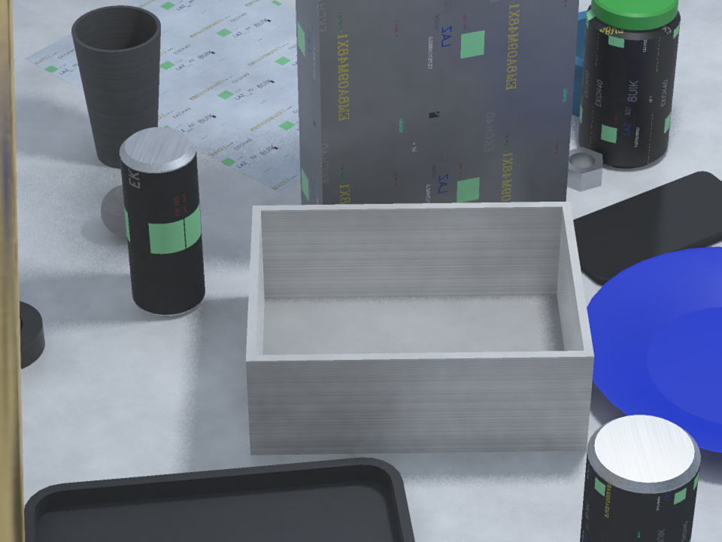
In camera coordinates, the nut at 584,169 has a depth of 5.4 ft.
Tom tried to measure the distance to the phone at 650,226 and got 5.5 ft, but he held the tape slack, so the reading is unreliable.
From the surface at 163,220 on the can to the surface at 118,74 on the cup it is 0.6 ft.
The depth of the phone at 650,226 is 5.3 ft.
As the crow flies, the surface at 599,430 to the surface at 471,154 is 1.2 ft.
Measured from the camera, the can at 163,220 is 4.9 ft away.
